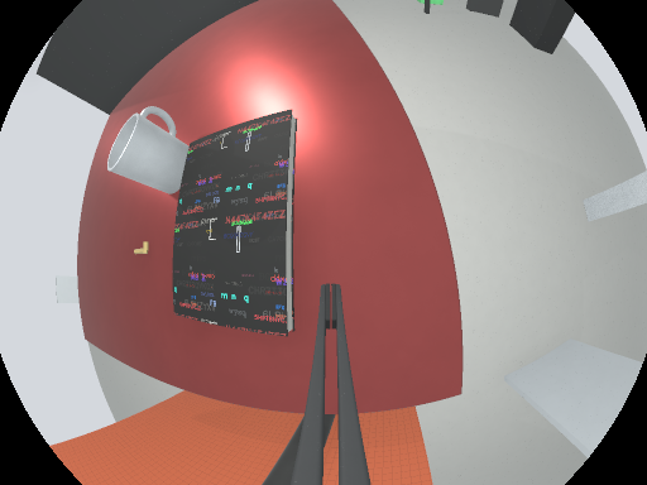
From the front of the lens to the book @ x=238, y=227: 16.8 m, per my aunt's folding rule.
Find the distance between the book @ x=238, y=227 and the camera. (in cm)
About 16.8 centimeters, going by the photo. Is 16.8 m a typo?
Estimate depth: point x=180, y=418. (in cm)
Approximately 42.8 centimeters.
